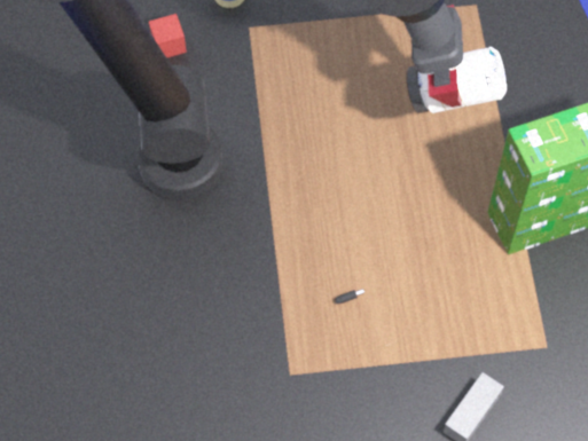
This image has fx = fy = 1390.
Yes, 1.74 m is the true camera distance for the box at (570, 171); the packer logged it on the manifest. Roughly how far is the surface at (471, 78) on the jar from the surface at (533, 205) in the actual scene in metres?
~0.19 m
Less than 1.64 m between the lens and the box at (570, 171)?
no
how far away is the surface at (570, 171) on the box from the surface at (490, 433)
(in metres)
~0.36 m
